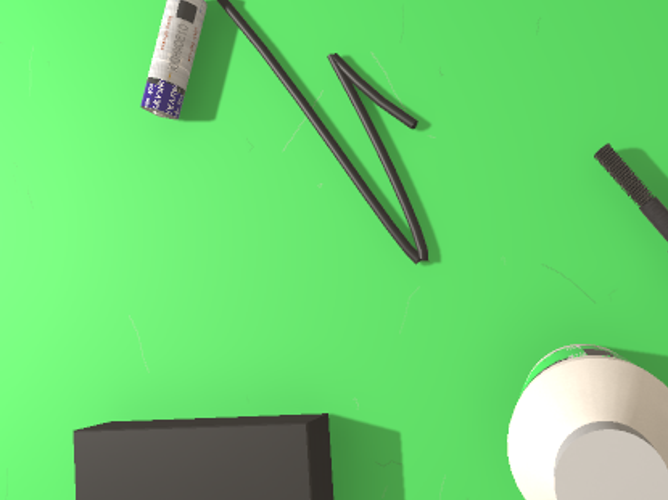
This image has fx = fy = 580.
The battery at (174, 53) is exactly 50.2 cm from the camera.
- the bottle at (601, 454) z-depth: 19.9 cm
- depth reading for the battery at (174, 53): 50.2 cm
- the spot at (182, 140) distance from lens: 52.3 cm
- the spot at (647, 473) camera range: 19.2 cm
